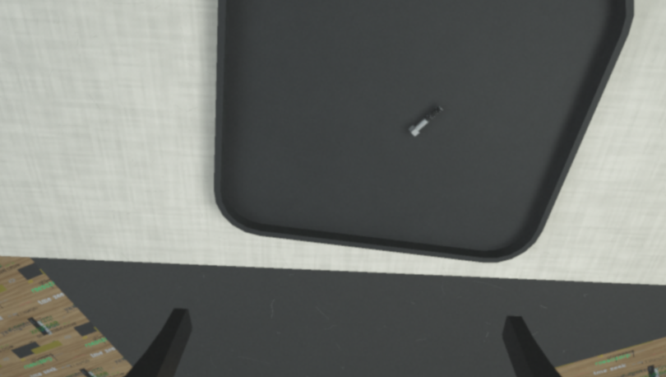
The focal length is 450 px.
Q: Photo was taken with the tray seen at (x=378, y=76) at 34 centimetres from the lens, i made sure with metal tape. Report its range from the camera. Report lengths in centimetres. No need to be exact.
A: 34 centimetres
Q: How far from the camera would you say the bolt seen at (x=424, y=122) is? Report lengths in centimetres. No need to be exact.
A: 35 centimetres
